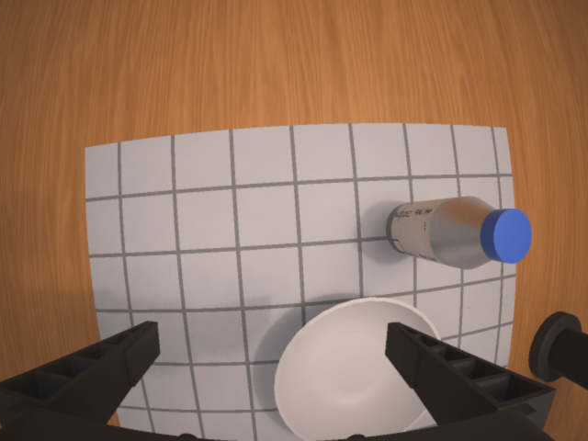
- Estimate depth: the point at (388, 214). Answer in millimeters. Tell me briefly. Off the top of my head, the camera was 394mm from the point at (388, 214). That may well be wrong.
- Close to 304mm.
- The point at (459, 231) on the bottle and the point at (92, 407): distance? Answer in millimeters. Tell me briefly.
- Somewhere around 200mm.
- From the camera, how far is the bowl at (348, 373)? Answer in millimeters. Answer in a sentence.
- I'd say 298mm.
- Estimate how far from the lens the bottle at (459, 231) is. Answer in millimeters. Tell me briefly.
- Close to 186mm.
